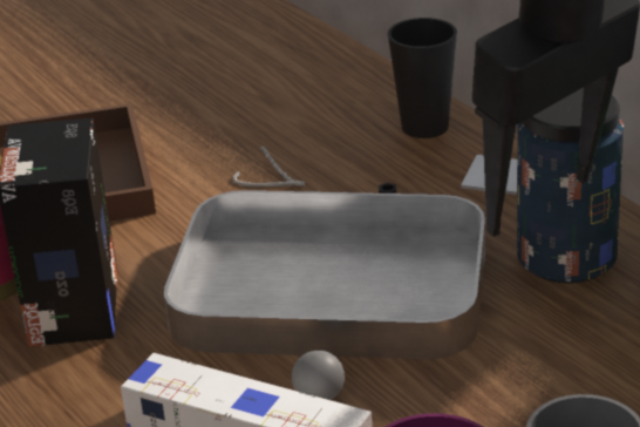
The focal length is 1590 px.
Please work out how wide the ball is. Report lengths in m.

About 0.038 meters

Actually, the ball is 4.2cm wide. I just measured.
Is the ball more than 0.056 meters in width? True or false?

False

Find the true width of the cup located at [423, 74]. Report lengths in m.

About 0.061 meters

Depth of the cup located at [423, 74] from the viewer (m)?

About 1.631 meters

